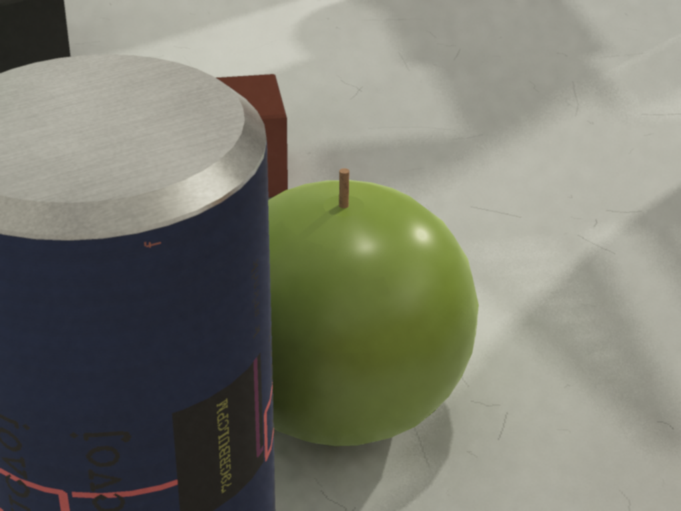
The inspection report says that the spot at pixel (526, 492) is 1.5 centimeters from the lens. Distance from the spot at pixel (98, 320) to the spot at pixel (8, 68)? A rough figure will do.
30 centimeters

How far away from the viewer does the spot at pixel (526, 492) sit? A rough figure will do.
About 33 centimeters, going by the photo. Is 1.5 centimeters a typo?

